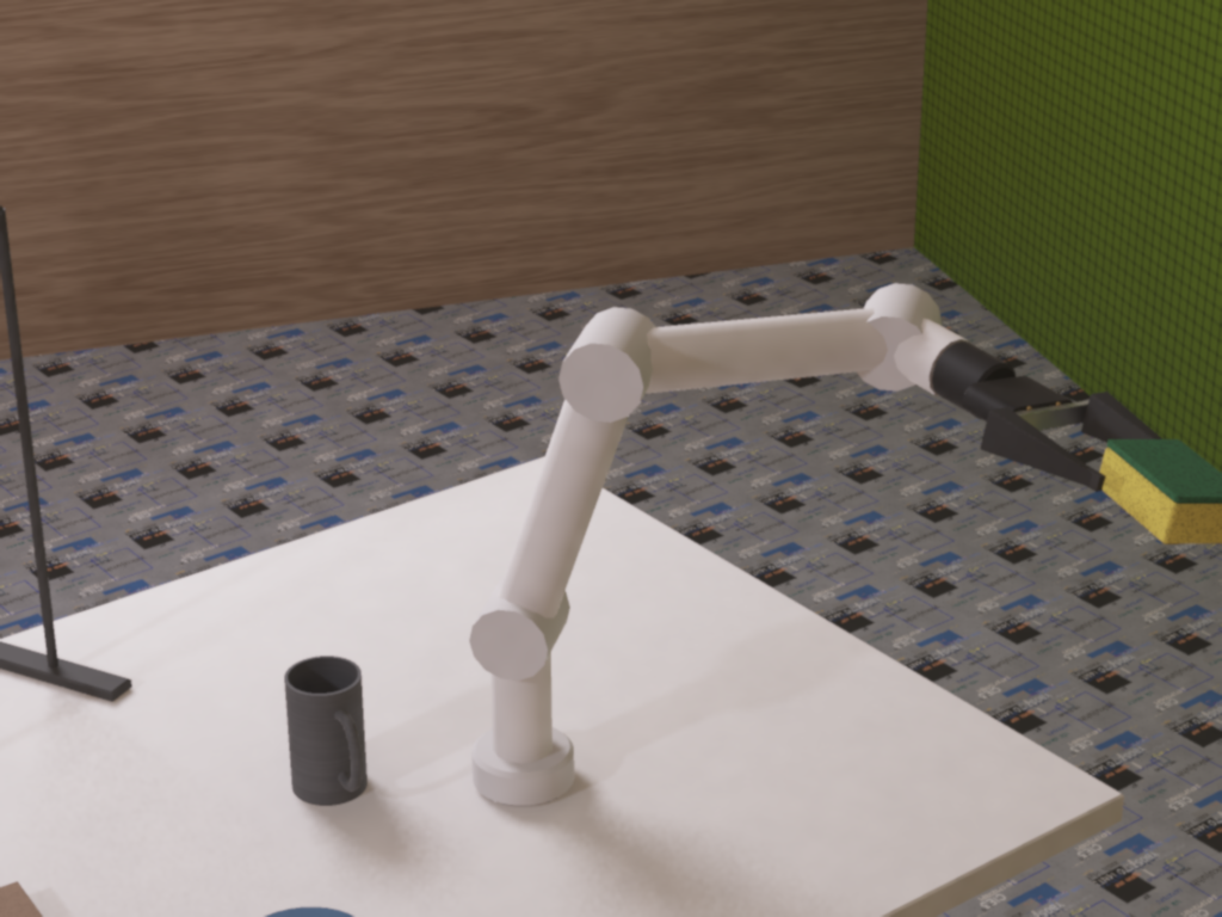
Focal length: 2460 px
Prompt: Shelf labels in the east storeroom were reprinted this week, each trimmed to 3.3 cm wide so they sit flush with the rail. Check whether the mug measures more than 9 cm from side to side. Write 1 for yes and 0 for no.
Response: 0

